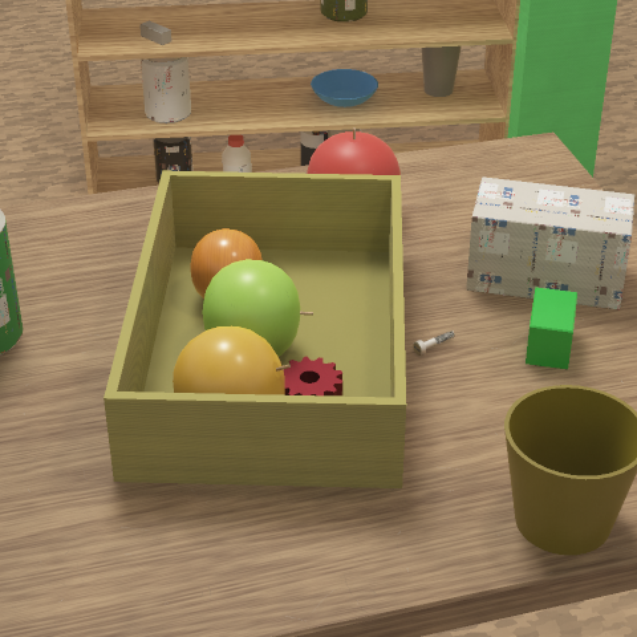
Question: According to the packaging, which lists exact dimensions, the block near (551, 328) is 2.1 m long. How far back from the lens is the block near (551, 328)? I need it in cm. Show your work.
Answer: 2.1 m can't be right, so I'll go by the picture.
Physical size ≈ 6.2 cm
Endpoints: (546, 365), (556, 290)
Size in pixels = √((556 - 546)² + (365 - 290)²) = 76 px
Focal length ≈ 1350 px
Distance from the camera = focal length · physical size / size in pixels = 1350 · 6.2 / 76 = 110.1 cm
